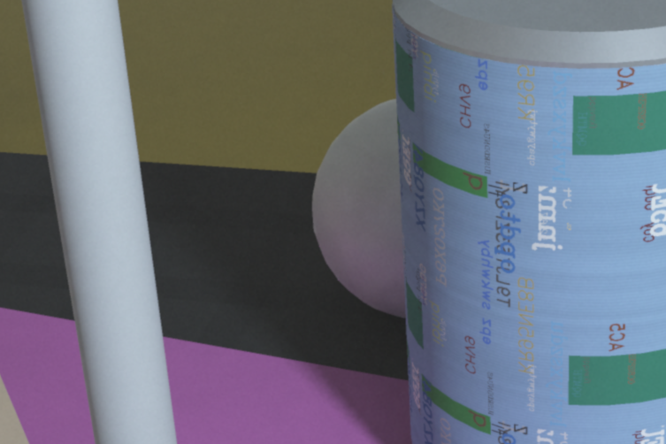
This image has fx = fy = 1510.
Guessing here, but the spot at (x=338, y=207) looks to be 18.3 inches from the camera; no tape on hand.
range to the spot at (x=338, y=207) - 14.4 inches
